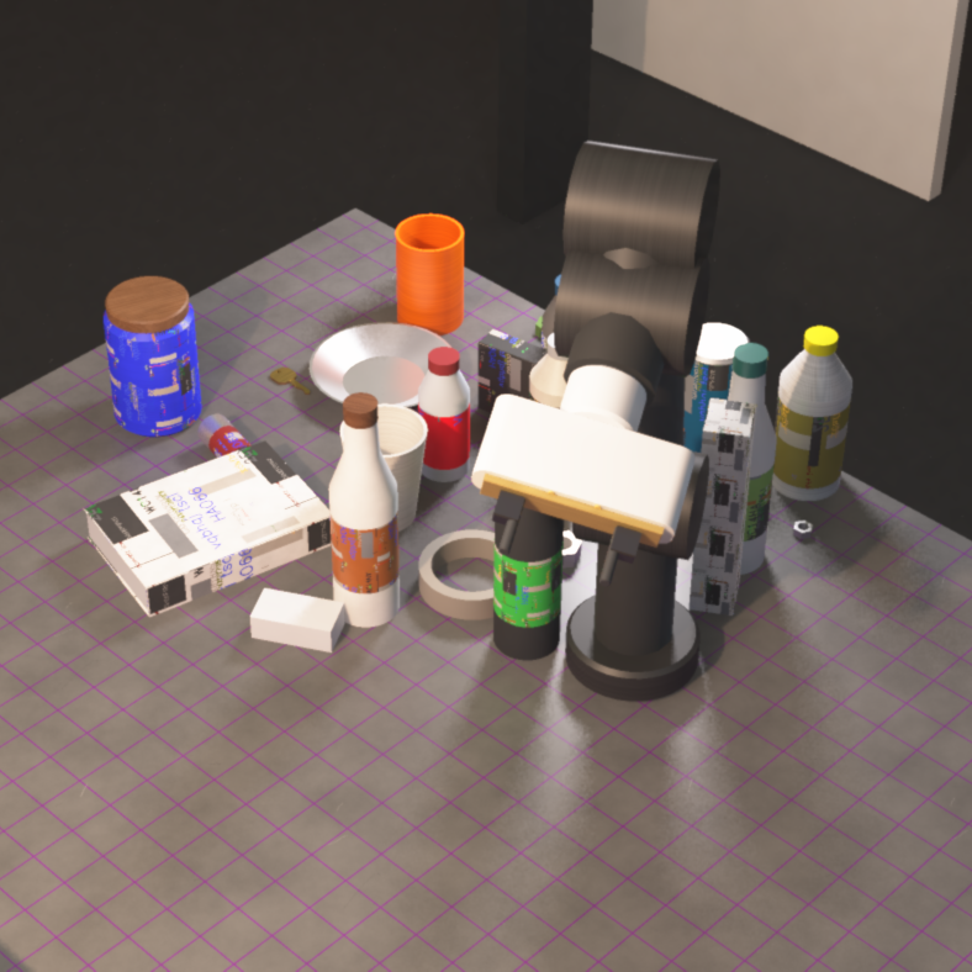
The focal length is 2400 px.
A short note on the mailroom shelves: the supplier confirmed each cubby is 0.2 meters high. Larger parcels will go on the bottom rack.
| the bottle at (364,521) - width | 0.06 meters |
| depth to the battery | 2.34 meters |
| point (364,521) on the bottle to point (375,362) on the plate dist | 0.42 meters |
